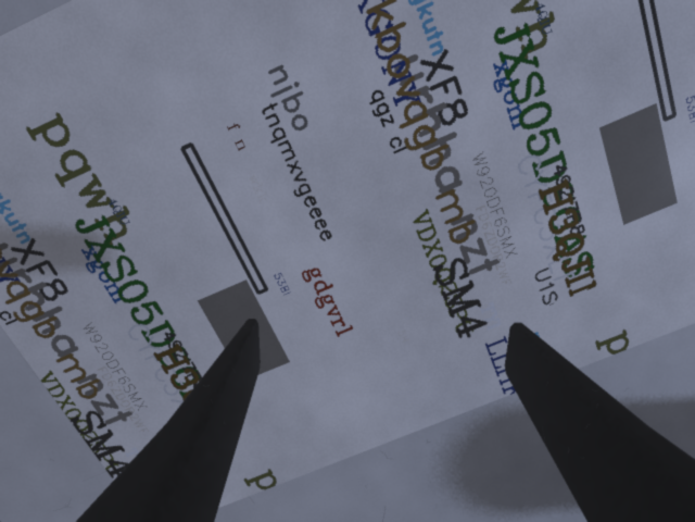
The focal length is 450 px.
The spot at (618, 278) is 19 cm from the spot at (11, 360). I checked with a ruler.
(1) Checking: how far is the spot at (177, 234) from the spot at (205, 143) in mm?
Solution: Around 28 millimeters.
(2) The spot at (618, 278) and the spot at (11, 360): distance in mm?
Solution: 190 millimeters.
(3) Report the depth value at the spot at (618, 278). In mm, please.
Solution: Around 140 millimeters.
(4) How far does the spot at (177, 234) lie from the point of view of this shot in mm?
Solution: Around 130 millimeters.
